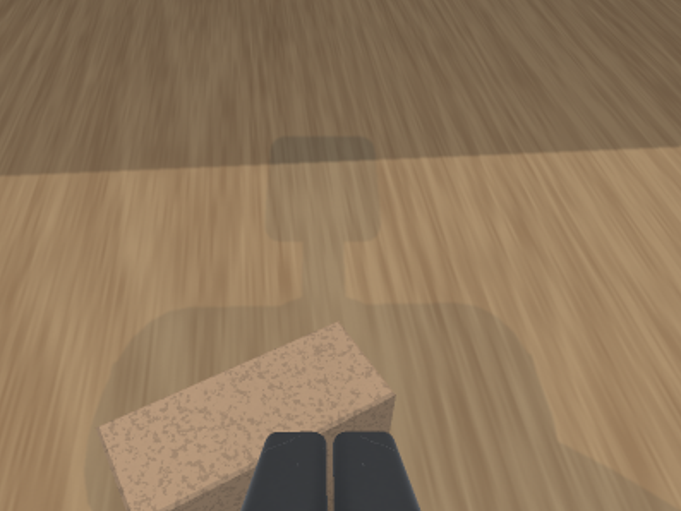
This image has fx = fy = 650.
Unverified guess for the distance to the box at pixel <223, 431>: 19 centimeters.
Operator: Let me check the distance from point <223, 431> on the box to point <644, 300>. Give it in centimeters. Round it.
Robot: 18 centimeters.
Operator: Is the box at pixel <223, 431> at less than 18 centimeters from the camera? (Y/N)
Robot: Y.
